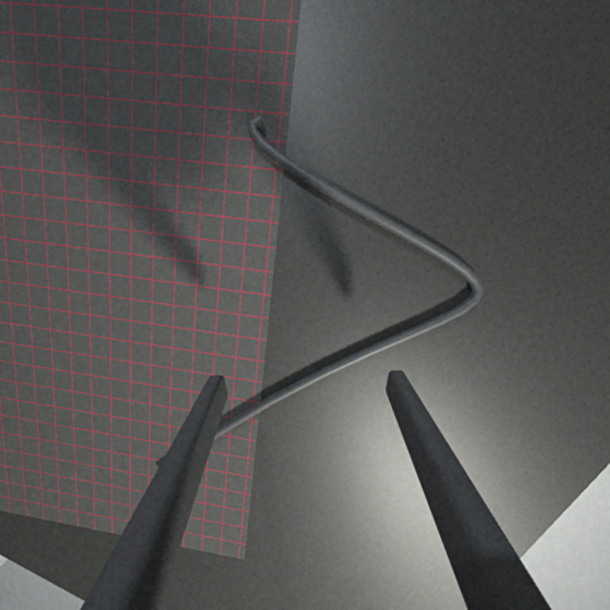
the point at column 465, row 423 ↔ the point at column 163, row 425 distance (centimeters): 22.2
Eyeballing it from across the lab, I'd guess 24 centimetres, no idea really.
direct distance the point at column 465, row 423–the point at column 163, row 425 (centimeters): 22.2
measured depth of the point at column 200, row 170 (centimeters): 15.6
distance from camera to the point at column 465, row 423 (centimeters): 16.8
